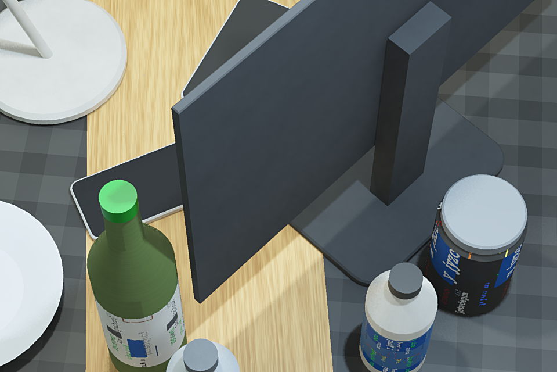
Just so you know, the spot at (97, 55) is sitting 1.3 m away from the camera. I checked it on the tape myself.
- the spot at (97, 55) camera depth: 1.3 m
